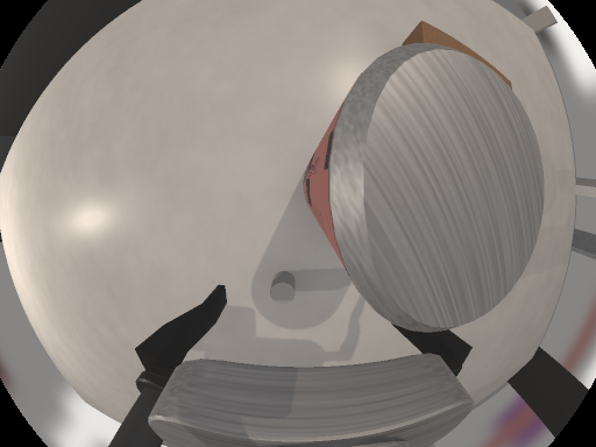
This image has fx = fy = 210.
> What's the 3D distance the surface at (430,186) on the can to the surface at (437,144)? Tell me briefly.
Just about 0.007 meters.
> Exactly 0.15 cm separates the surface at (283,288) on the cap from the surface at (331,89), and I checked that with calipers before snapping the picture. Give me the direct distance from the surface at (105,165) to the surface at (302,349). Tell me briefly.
0.267 meters or so.
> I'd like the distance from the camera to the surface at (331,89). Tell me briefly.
0.134 meters from the camera.
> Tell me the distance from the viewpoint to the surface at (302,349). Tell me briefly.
0.173 meters from the camera.
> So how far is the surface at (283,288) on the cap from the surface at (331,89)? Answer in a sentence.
It looks closer to 0.15 meters, so I'd double-check that 0.15 cm.
